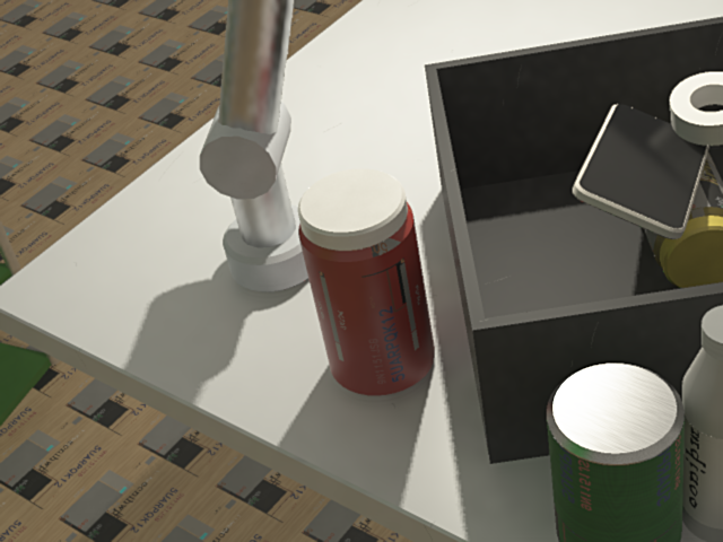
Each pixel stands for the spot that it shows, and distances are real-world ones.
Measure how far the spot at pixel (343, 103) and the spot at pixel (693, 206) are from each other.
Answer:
39.6cm
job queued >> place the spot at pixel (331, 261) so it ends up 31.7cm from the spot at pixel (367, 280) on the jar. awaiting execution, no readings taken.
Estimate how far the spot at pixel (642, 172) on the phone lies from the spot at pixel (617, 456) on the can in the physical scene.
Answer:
25.8cm
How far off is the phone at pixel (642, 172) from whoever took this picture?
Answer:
85.4cm
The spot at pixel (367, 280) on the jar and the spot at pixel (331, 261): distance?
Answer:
2.7cm
